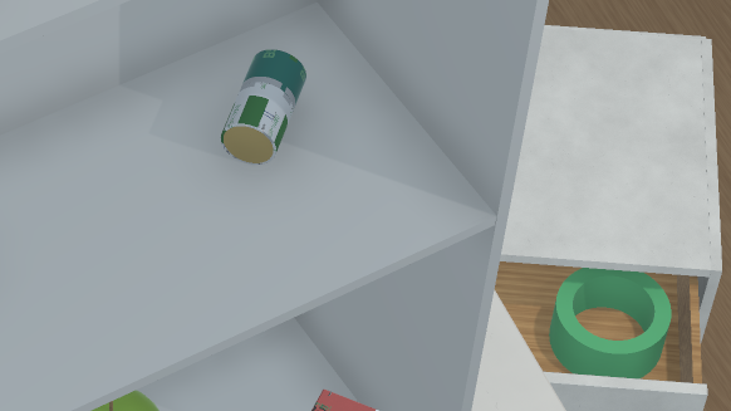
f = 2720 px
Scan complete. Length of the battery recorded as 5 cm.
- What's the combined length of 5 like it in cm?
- 25 cm
